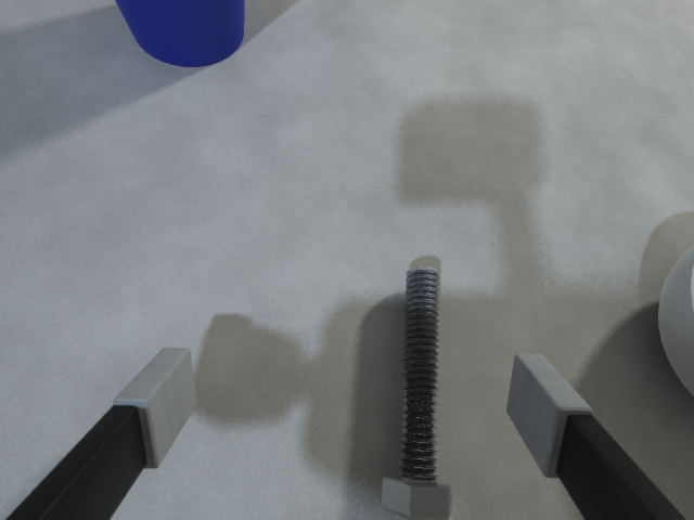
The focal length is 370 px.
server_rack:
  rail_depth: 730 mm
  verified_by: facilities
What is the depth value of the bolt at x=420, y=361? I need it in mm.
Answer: 120
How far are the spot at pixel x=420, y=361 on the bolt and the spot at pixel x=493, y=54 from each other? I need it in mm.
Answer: 171
